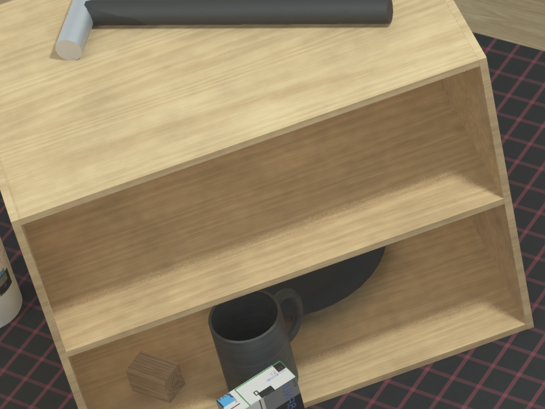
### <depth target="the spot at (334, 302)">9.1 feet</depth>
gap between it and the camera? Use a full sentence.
Relative to the camera, the spot at (334, 302) sits at a depth of 9.1 feet.

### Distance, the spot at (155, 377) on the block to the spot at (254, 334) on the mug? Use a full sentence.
The segment joining the spot at (155, 377) on the block and the spot at (254, 334) on the mug has a length of 0.4 feet.

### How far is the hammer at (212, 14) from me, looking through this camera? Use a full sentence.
The range from the camera to the hammer at (212, 14) is 8.4 feet.

